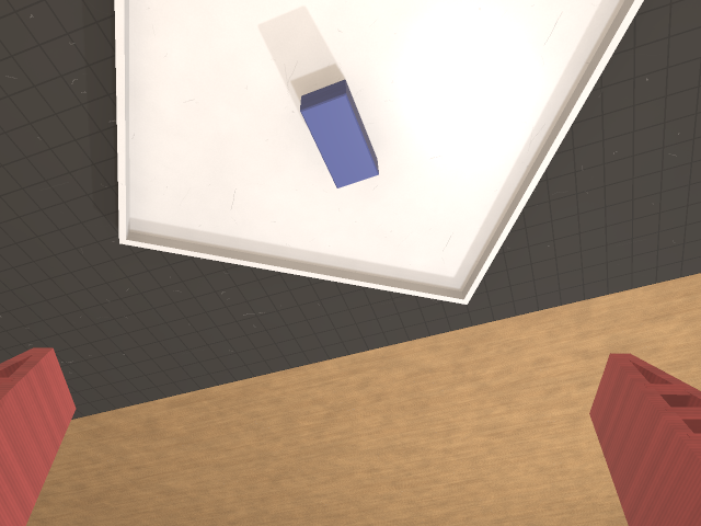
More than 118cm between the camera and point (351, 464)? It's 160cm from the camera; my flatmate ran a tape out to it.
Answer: yep
